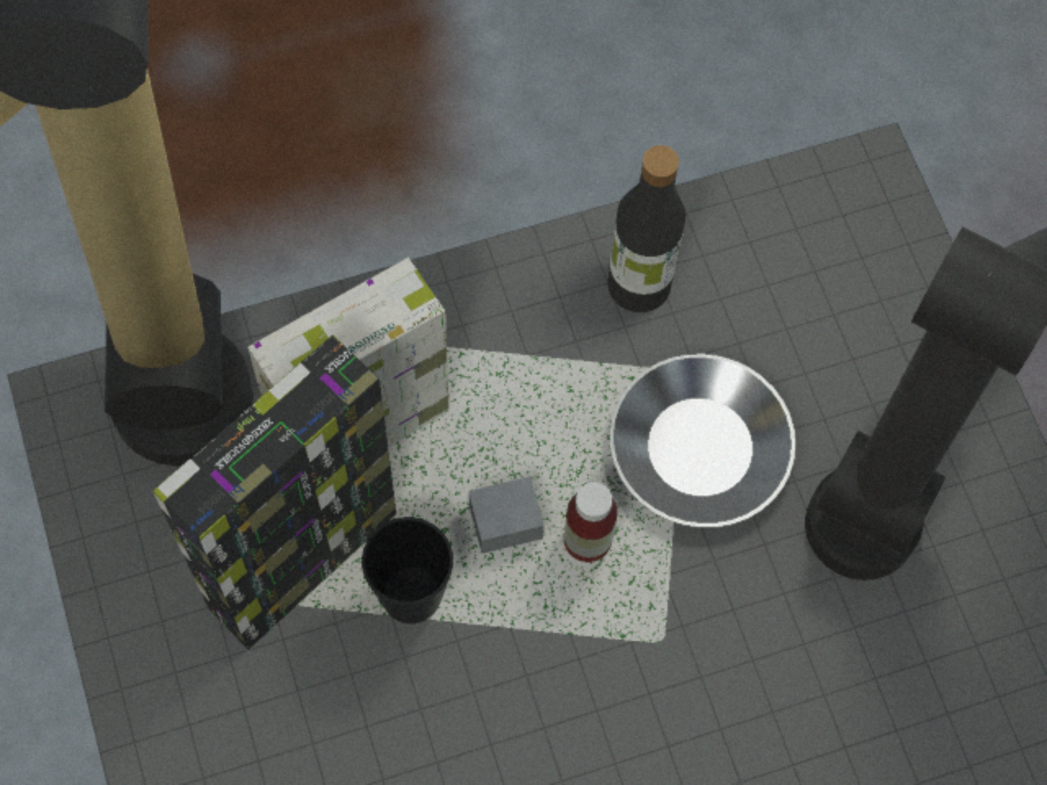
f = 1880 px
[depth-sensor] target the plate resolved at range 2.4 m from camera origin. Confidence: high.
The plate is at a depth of 2.4 m.
